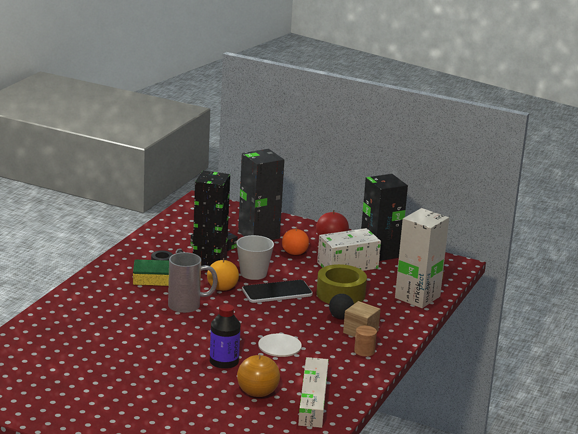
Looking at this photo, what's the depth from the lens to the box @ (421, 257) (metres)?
3.06 meters
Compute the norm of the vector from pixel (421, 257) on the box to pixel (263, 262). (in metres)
0.36 meters
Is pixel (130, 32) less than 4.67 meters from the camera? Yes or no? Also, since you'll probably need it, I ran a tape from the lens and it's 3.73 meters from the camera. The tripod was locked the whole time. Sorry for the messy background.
yes
